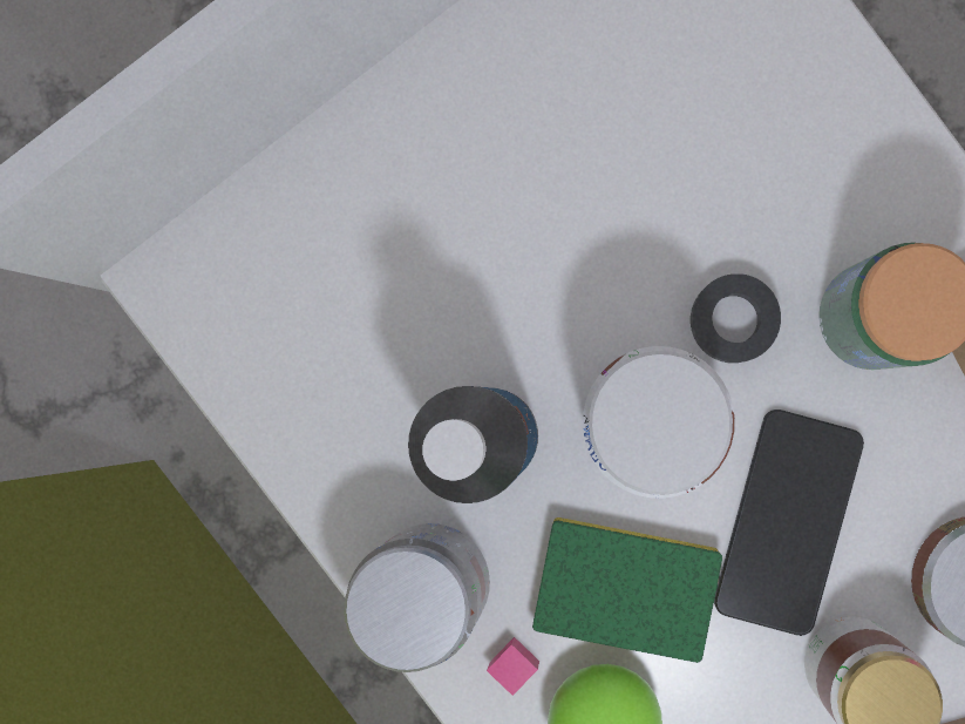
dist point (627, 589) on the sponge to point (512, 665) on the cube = 0.09 meters.
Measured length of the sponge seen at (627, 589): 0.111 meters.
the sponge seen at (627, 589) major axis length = 0.111 meters.
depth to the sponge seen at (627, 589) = 0.725 meters.
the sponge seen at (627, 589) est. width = 0.075 meters.
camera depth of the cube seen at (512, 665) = 0.728 meters.
